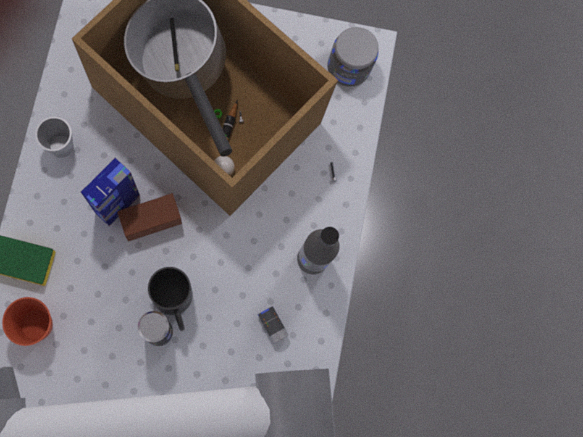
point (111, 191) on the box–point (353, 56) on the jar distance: 0.52 m
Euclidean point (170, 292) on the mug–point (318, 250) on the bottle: 0.31 m
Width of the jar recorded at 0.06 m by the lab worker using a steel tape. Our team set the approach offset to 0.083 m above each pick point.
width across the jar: 0.06 m
